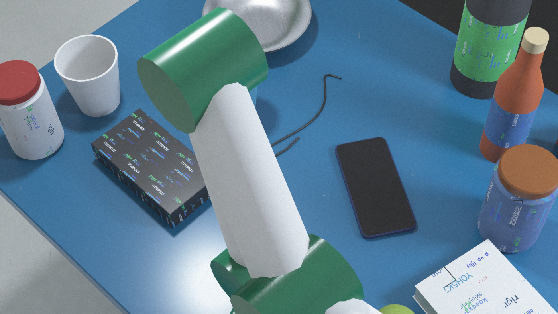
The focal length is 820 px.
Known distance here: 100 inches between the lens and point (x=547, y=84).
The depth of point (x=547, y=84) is 100 inches.
